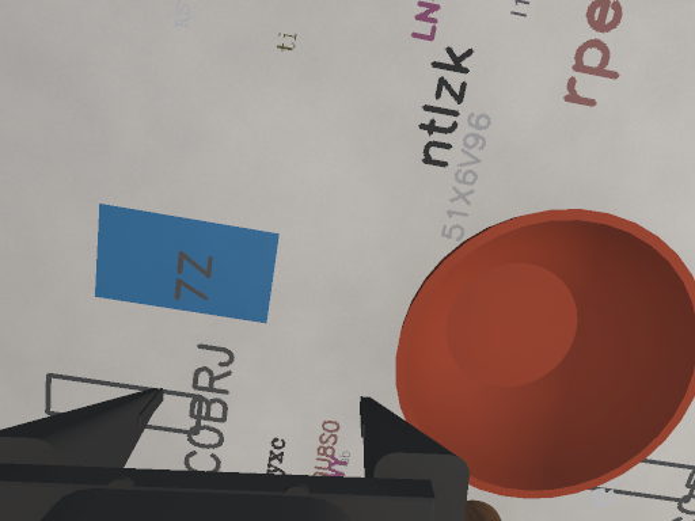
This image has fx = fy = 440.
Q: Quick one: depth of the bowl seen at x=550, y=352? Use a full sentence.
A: The bowl seen at x=550, y=352 is at a depth of 0.16 m.
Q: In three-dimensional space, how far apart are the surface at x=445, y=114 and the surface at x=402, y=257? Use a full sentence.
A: A string stretched from the surface at x=445, y=114 to the surface at x=402, y=257 would measure 0.05 m.
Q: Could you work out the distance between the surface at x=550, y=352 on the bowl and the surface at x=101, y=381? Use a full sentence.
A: Measured in 3D, the distance from the surface at x=550, y=352 on the bowl to the surface at x=101, y=381 is 0.166 m.
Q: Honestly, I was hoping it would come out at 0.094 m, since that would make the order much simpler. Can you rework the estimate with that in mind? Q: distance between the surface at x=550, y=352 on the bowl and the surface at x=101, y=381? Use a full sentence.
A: Measured in 3D, the distance from the surface at x=550, y=352 on the bowl to the surface at x=101, y=381 is 0.166 m.
